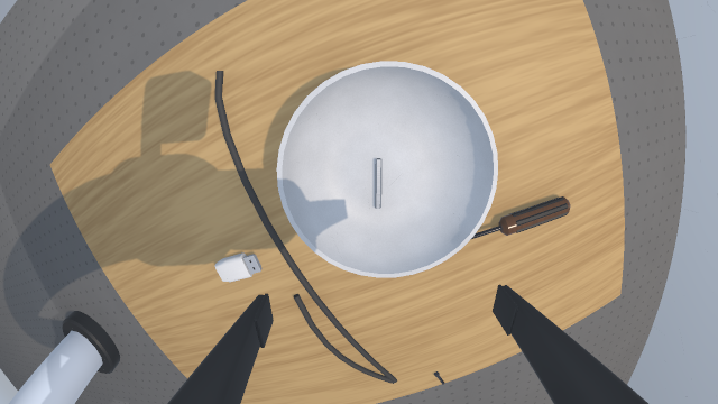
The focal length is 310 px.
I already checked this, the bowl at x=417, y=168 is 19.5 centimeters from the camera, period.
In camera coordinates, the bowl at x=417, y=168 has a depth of 19.5 centimeters.
